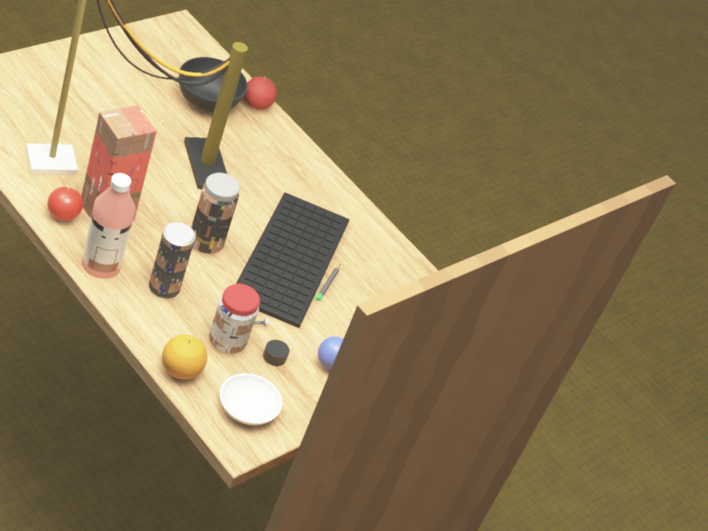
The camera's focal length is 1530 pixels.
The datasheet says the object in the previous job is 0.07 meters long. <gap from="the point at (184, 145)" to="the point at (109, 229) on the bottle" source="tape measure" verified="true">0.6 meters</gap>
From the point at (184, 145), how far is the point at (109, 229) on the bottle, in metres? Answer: 0.6 meters
